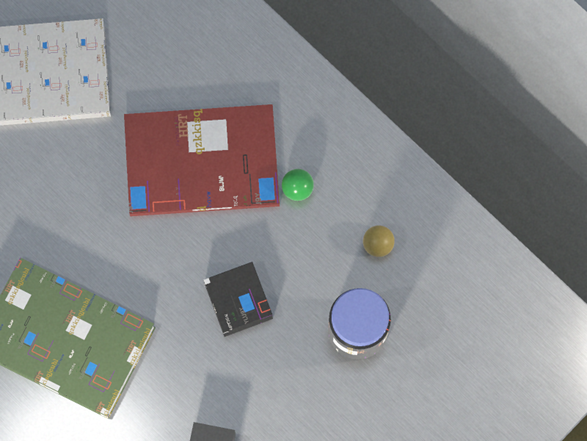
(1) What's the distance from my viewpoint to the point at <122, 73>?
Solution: 3.06 m
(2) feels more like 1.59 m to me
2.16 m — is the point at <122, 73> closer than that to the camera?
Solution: no
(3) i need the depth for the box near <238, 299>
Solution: 2.96 m
